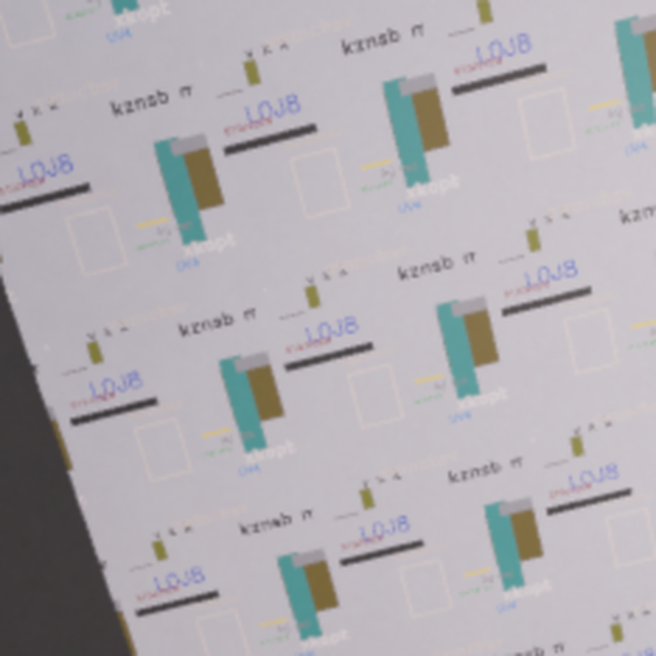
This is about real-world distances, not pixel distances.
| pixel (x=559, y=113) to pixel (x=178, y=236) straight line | 4.6 in |
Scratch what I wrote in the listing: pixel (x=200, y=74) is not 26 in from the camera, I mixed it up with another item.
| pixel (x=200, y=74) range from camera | 12.4 in |
